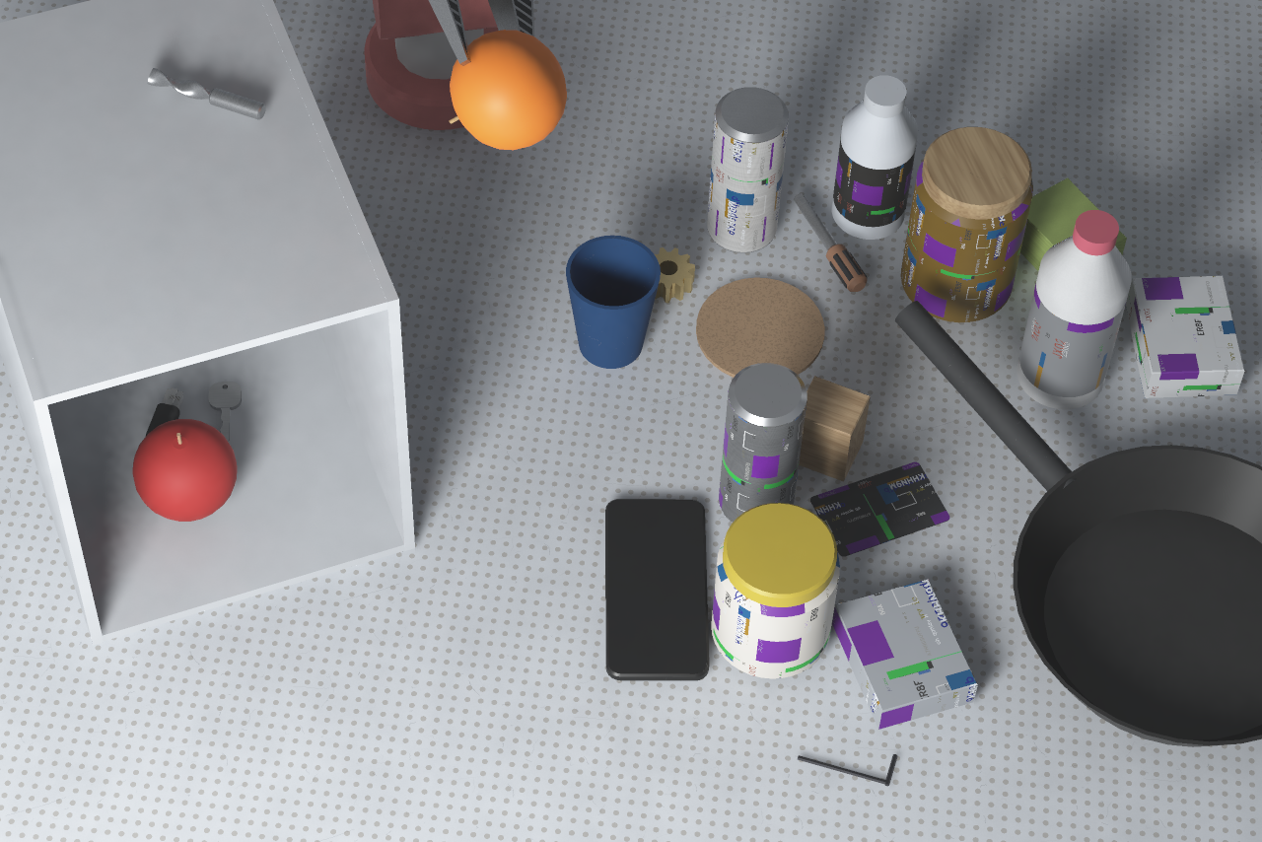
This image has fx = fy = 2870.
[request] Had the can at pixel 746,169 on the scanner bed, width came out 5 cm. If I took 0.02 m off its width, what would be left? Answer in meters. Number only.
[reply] 0.03
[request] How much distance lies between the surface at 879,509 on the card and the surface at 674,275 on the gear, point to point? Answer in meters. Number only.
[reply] 0.23
